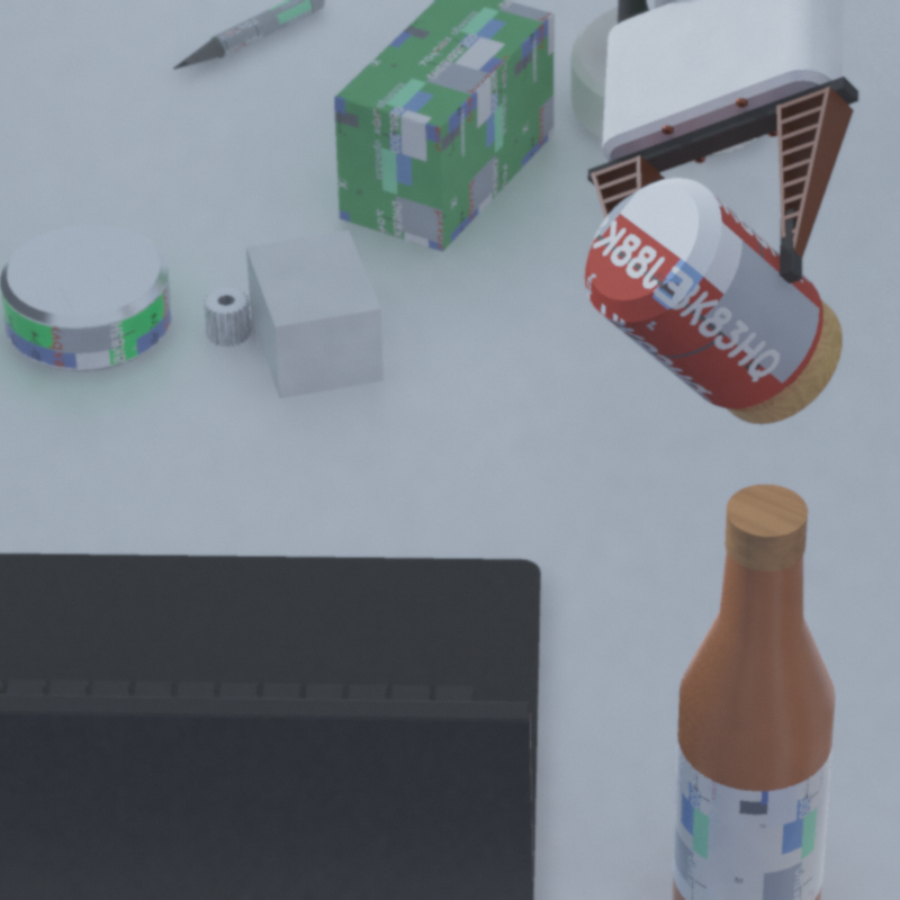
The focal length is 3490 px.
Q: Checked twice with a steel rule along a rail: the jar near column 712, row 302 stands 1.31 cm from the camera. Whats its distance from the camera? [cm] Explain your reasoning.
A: 1.31 cm can't be right, so I'll go by the picture.
Actual size ≈ 10.8 cm
Edge pixels: (611, 213), (816, 397)
Size in the image = √((816 − 611)² + (397 − 213)²) = 275 px
Depth = focal length × actual size / size in the image = 3490 × 10.8 / 275 = 137.1 cm
